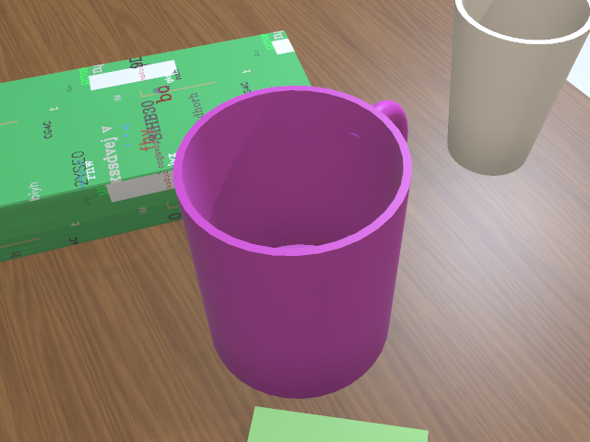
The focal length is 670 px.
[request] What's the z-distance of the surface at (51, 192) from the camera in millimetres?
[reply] 318 millimetres
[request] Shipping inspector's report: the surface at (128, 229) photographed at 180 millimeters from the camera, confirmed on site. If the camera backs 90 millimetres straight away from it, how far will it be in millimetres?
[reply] 270 millimetres
